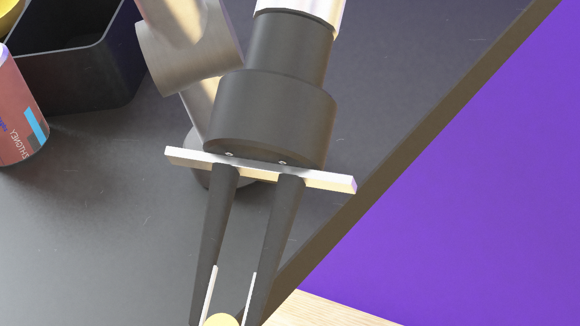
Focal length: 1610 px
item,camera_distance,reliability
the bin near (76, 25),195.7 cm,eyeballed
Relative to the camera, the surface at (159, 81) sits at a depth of 140.3 cm.
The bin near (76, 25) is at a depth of 177.7 cm.
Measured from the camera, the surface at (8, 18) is 181 cm away.
